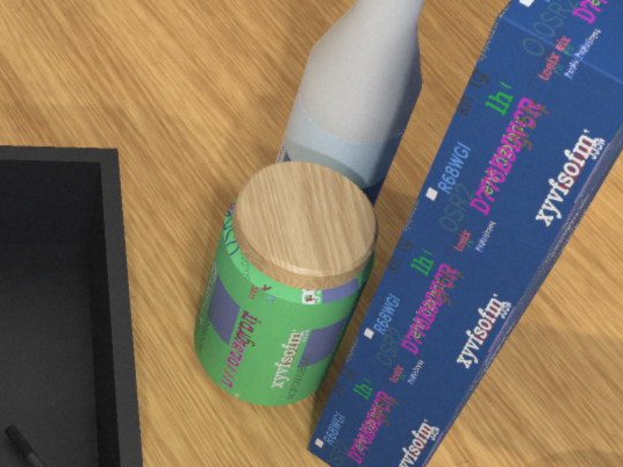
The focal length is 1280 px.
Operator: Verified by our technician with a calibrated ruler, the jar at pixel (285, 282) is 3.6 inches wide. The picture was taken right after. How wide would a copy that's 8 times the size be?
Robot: 28.8 inches
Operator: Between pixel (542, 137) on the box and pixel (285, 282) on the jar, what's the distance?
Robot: 8.8 inches
